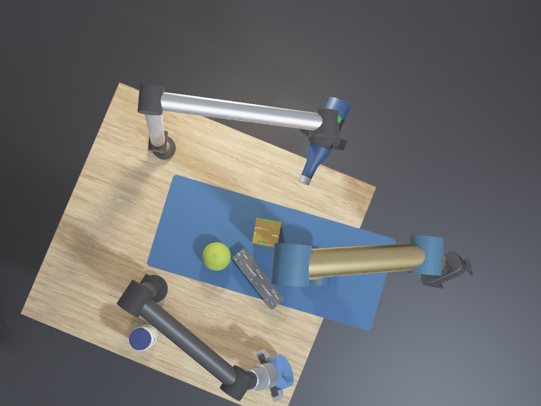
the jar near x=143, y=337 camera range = 8.2 feet.
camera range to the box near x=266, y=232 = 8.3 feet.
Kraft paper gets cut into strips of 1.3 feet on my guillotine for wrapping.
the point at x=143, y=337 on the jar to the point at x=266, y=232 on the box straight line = 1.5 feet.
